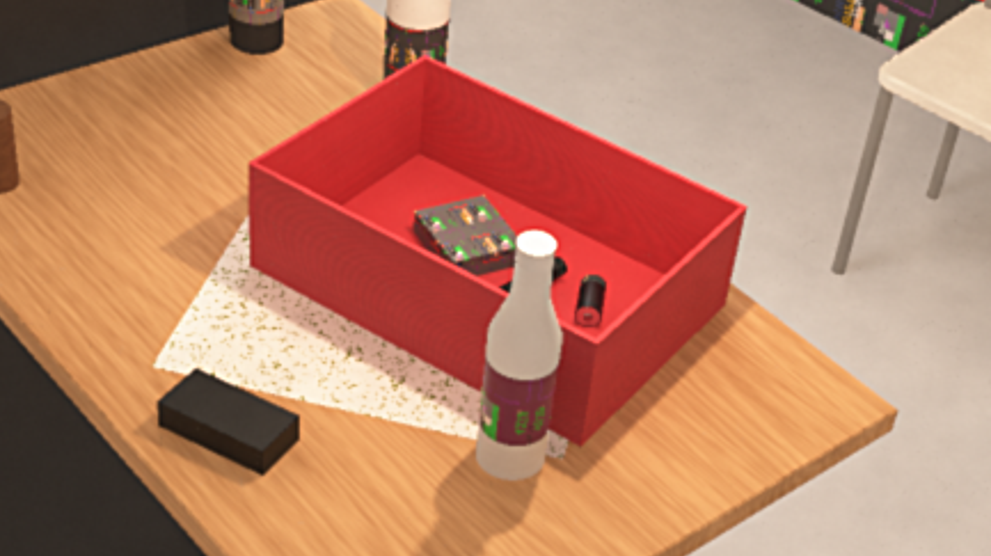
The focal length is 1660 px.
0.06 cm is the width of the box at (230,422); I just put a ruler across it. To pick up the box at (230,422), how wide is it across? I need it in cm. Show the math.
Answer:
0.06 cm can't be right, so I'll go by the picture.
Depth: about 138.7 cm
Edge pixels: (213, 452), (242, 390)
Span in pixels = sqrt((242 - 213)^2 + (452 - 390)^2) = 68 px
Actual span = depth * span in pixels / focal length = 138.7 * 68 / 1660 = 5.7 cm
